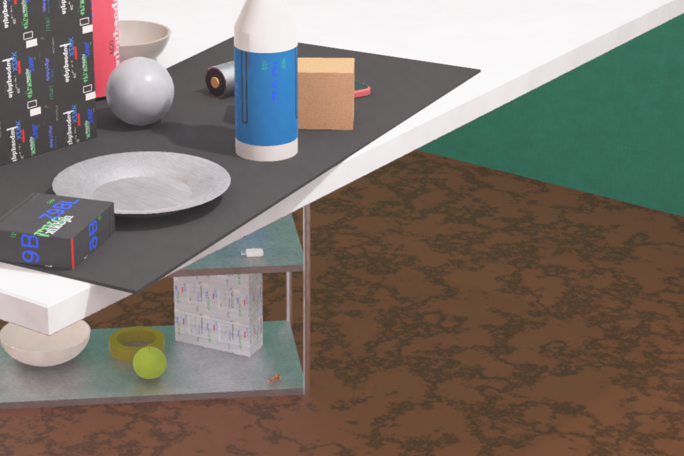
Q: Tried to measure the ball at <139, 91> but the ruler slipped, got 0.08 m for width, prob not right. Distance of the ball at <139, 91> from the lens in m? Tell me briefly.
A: Depth: 1.73 m.
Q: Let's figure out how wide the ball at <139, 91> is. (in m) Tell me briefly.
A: I'd say 0.07 m.
